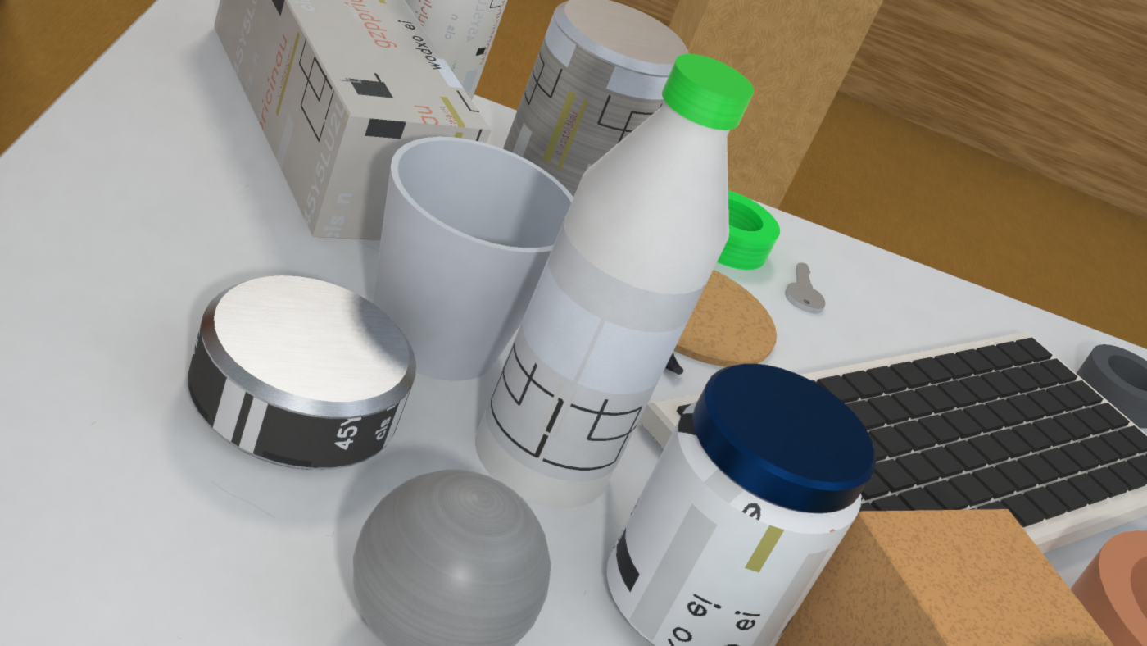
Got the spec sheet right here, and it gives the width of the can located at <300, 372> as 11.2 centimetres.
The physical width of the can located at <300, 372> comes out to 11.2 centimetres.
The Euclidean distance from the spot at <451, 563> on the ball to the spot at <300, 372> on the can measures 16.5 centimetres.
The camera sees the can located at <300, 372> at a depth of 74.1 centimetres.
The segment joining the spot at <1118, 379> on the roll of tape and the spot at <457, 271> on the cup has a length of 58.3 centimetres.
